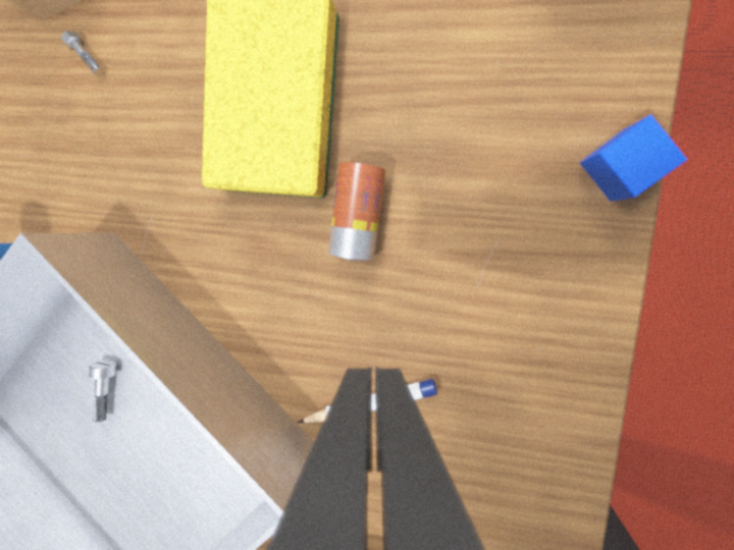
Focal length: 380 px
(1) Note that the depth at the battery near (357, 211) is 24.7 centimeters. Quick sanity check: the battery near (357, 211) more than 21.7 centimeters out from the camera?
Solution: yes
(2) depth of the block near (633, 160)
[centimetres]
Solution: The camera is 21.7 centimeters from the block near (633, 160).
